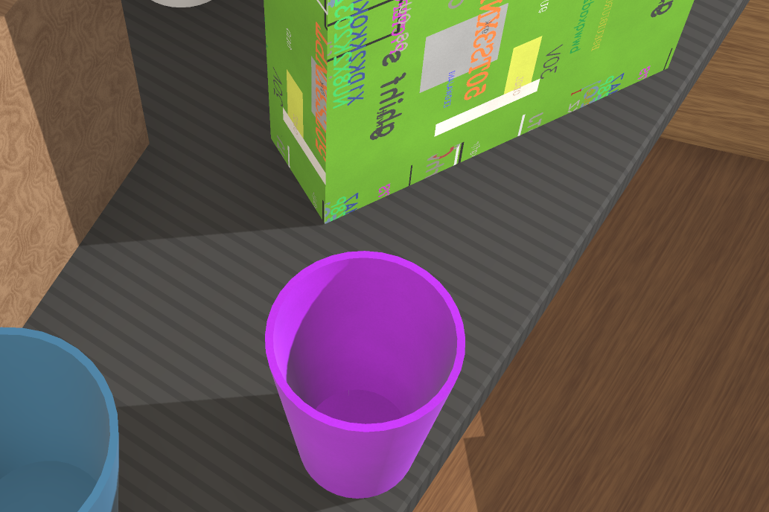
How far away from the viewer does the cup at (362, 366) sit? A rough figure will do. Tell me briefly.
The cup at (362, 366) is at a depth of 53 centimeters.

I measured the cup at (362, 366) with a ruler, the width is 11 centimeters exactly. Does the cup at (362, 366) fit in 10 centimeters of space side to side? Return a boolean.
False

